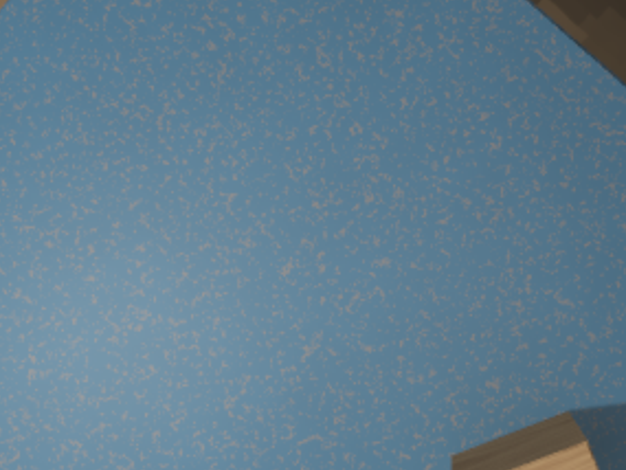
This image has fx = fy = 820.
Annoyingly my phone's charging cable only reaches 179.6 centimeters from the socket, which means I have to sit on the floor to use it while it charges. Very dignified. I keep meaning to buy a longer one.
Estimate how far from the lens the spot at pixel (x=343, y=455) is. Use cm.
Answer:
43.3
